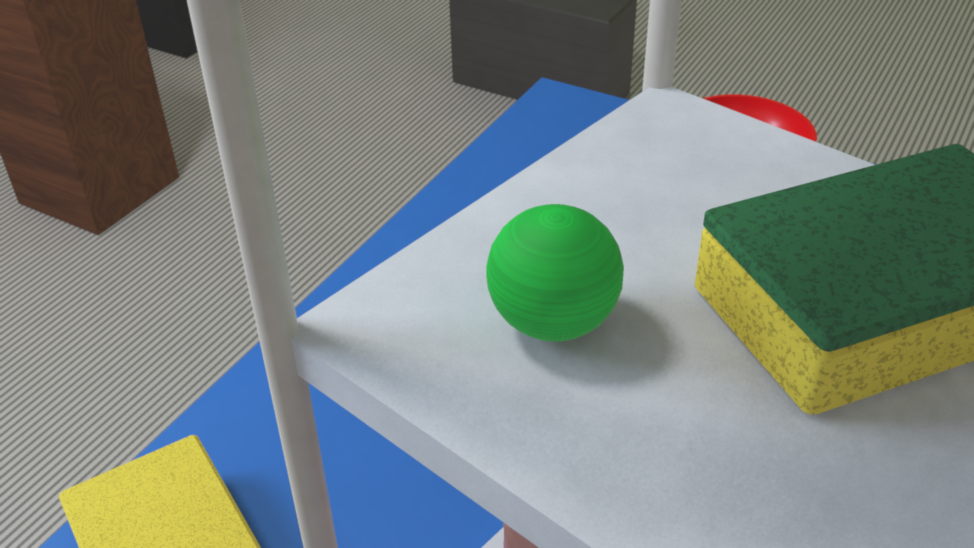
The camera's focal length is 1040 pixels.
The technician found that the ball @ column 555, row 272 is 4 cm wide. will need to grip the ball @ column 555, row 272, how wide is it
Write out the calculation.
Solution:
True size ≈ 4.0 cm, as given
Answer: 4.0 cm
